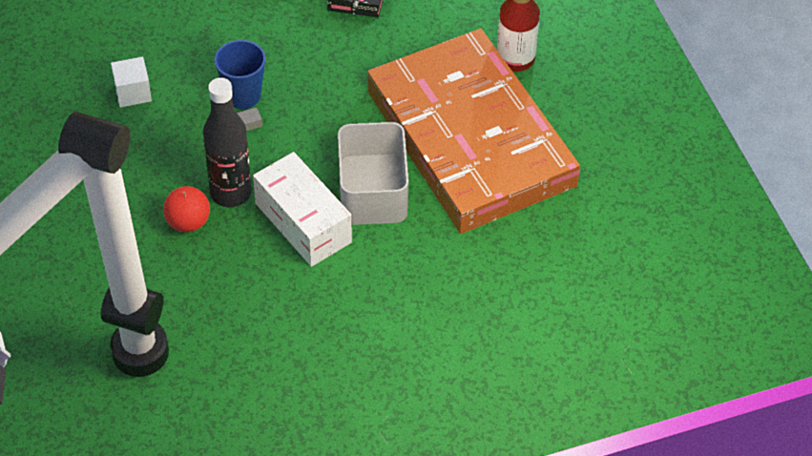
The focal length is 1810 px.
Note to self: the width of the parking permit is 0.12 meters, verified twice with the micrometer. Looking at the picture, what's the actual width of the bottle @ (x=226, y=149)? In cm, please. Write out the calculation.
Depth ≈ 248.9 cm
Opposite edges: (205, 144), (246, 140)
Apparent size = √((246 − 205)² + (144 − 140)²) = 41 px
Actual size = depth × apparent size / focal length = 248.9 × 41 / 1810 = 5.6 cm
